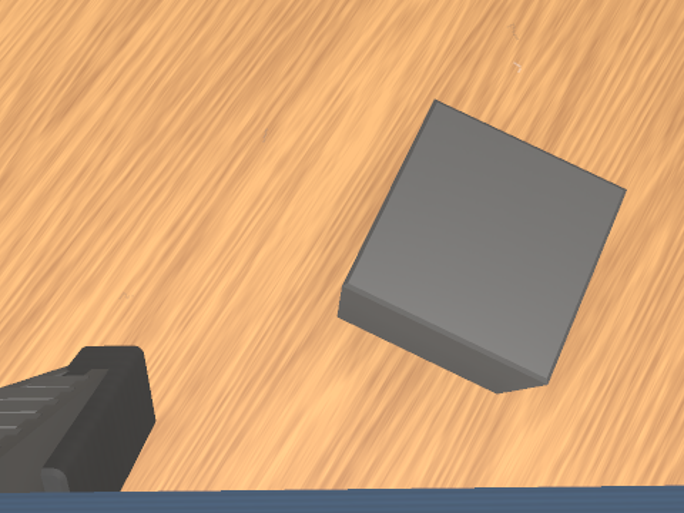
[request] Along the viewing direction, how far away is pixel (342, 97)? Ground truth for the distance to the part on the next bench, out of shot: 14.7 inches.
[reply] 8.4 inches
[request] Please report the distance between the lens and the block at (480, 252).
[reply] 6.2 inches
